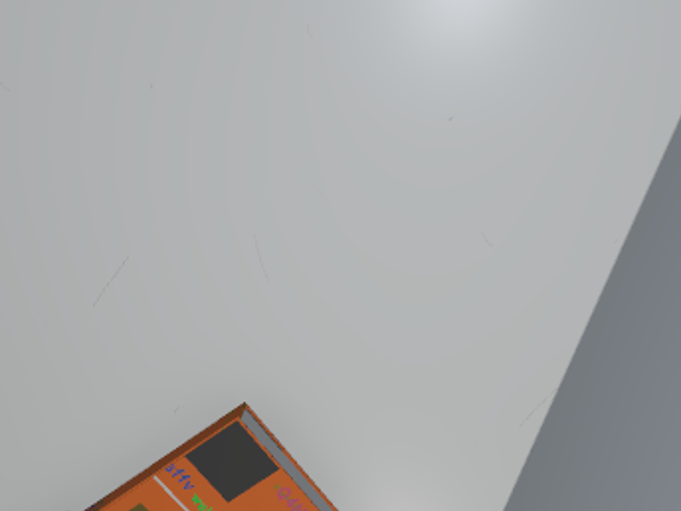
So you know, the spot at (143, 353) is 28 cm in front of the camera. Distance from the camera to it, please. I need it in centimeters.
Using the given value, 28 cm.

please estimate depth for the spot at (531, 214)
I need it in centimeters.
It's 26.2 cm away.

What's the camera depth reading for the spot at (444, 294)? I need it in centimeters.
Depth: 27 cm.

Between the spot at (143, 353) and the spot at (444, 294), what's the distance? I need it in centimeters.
Straight line: 16.5 cm.

